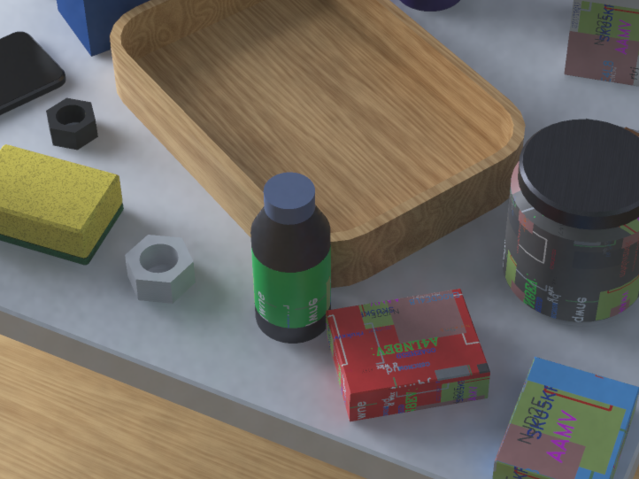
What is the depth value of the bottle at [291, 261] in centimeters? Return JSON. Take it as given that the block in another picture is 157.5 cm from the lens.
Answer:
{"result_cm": 96.8}
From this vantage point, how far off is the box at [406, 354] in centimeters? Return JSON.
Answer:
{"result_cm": 98.3}
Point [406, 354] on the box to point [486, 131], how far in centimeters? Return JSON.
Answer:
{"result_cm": 21.9}
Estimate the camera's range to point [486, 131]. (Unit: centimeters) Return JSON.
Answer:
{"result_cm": 113.7}
